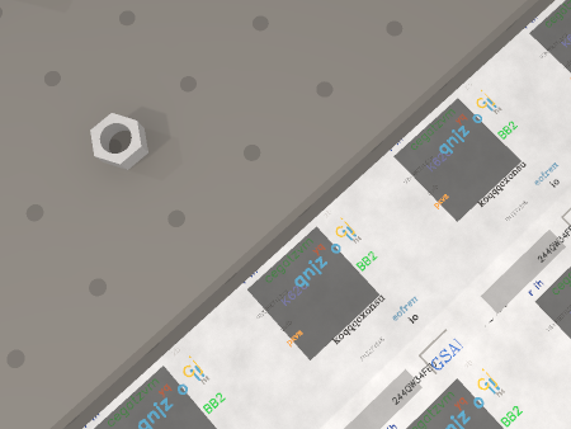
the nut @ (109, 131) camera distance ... 16.7 cm.
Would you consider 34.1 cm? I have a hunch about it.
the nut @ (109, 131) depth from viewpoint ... 16.7 cm.
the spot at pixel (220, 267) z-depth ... 16.2 cm.
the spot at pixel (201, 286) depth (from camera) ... 16.1 cm.
